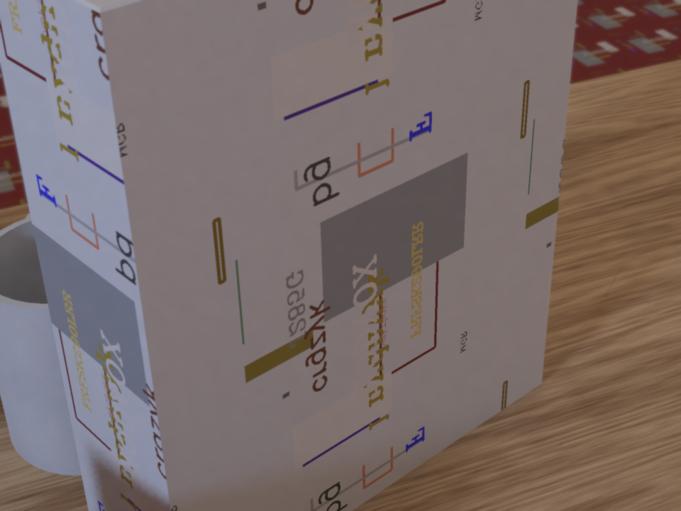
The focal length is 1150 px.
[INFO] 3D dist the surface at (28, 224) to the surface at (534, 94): 0.2 m
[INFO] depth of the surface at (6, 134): 2.36 m
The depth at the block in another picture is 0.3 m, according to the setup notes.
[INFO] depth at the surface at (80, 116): 0.29 m
